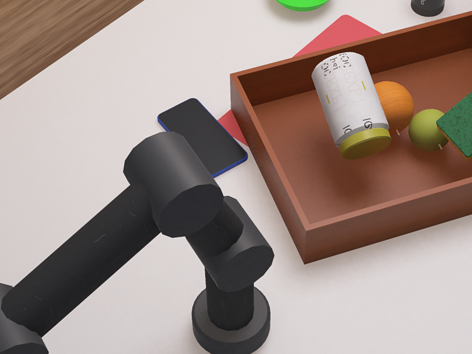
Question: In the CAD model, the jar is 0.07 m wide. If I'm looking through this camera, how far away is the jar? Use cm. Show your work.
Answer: Physical size = 7.0 cm (your figure)
Endpoints: (325, 114), (377, 96)
Apparent size = √((377 - 325)² + (114 - 96)²) = 55 px
Focal length ≈ 1130 px
Distance = focal length · physical size / apparent size = 1130 · 7.0 / 55 = 143.8 cm
